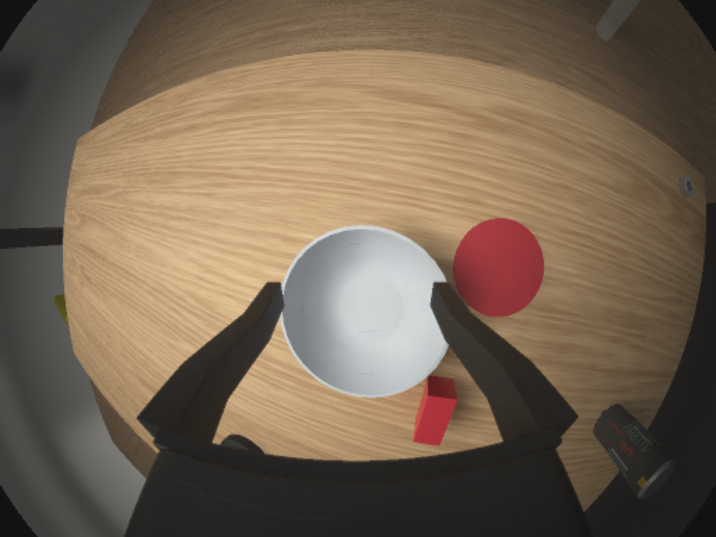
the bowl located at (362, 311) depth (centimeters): 25
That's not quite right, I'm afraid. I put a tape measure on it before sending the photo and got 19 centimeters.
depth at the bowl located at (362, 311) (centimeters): 19
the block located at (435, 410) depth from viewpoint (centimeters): 16
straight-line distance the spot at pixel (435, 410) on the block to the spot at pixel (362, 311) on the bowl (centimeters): 9
